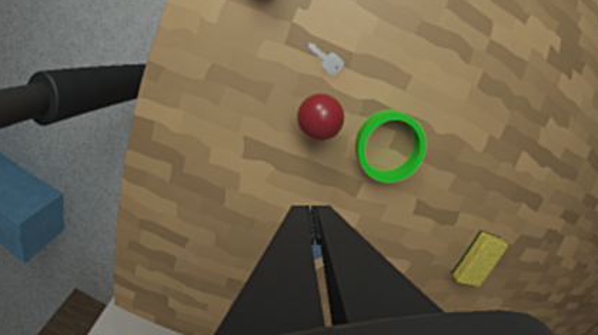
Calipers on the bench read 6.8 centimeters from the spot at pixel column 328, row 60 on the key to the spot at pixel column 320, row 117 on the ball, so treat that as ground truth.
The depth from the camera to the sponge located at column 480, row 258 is 35.1 centimeters.
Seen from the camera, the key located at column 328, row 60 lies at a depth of 28.6 centimeters.
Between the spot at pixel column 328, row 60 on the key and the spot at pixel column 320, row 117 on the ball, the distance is 6.8 centimeters.
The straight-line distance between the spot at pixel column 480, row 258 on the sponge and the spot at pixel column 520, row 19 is 32 centimeters.
